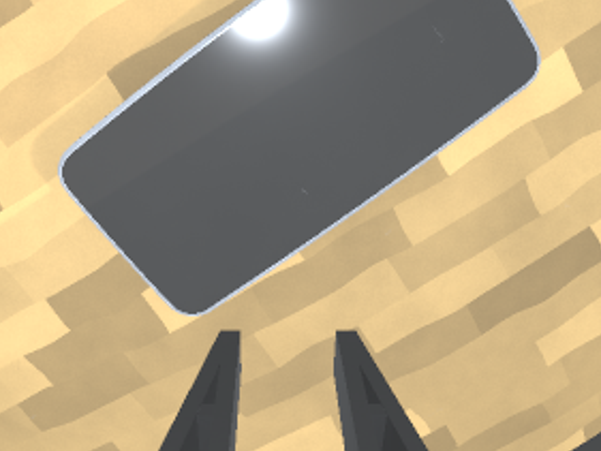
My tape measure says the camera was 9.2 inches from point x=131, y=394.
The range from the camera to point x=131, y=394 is 9.2 inches.
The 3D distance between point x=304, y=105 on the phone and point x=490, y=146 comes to 2.8 inches.
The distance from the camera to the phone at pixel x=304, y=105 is 7.3 inches.
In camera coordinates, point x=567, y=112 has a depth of 8 inches.
